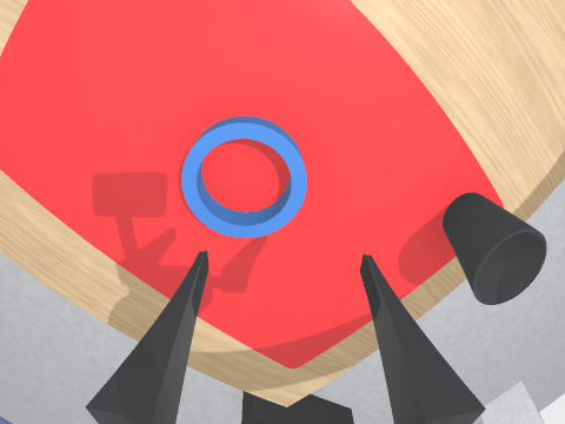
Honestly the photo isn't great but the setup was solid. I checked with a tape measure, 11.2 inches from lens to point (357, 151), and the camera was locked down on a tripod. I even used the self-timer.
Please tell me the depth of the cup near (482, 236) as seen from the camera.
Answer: 9.7 inches
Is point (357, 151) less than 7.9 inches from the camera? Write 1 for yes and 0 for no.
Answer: 0
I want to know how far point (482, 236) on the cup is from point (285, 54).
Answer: 8.4 inches
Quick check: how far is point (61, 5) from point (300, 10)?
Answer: 7.9 inches
